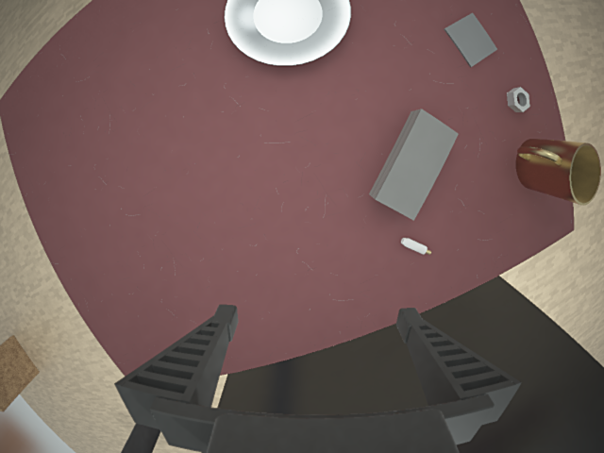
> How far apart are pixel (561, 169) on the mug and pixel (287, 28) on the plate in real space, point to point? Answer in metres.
0.382 metres
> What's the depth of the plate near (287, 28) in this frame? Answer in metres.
0.299 metres
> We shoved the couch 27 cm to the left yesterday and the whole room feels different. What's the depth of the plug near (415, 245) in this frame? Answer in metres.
0.367 metres
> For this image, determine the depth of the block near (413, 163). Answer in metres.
0.313 metres
